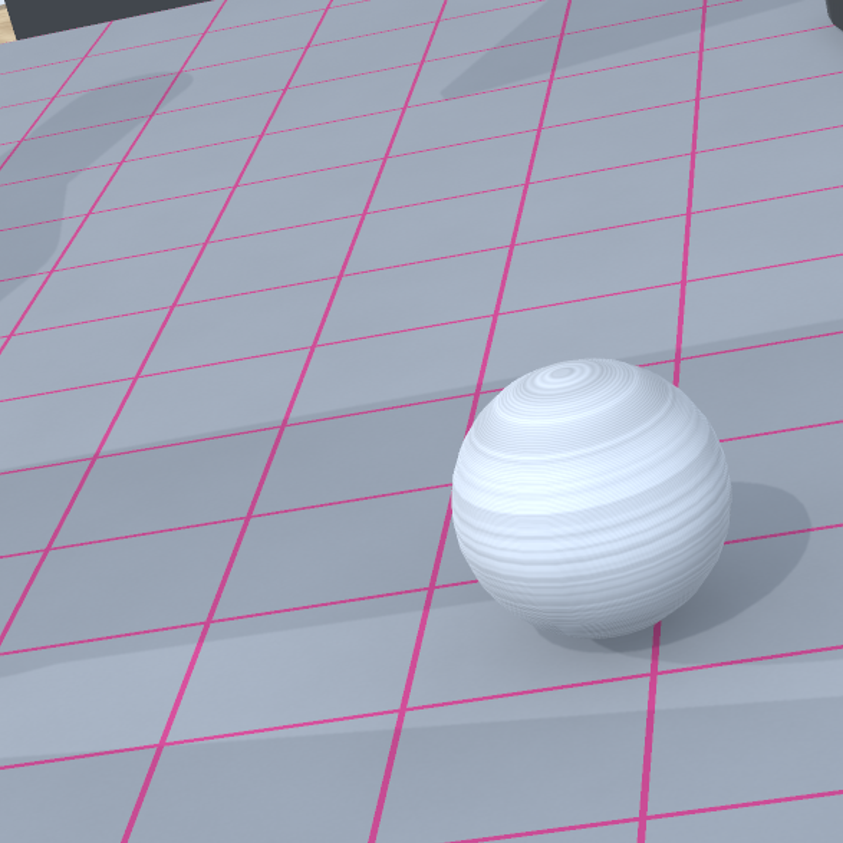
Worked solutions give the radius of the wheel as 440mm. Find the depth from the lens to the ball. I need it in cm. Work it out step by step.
Real size: about 3.9 cm
Edge pixels: (493, 399), (690, 596)
Size in pixels = sqrt((690 - 493)^2 + (596 - 399)^2) = 279 px
Focal length: about 2650 px
Depth = focal length * real size / size in pixels = 2650 * 3.9 / 279 = 37.0 cm
